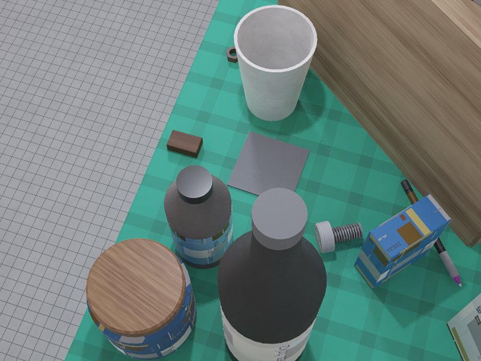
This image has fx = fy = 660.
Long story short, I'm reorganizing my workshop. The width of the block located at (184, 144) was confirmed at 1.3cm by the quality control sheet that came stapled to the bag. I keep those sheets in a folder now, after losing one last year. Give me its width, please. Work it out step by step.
Actual span = 1.3 cm (from the question)
No estimate is needed, so the answer is 1.3 cm.
